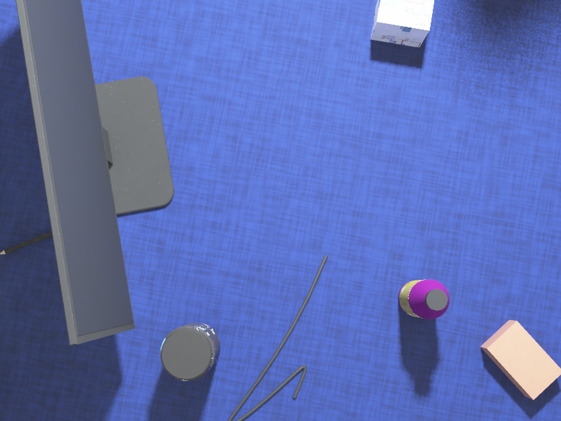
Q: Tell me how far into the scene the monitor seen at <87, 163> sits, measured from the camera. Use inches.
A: Close to 43.8 in.
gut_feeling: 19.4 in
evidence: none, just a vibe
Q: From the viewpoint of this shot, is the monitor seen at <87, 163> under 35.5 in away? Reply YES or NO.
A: NO
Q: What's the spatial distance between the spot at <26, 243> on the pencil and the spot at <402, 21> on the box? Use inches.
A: roughly 27.5 in
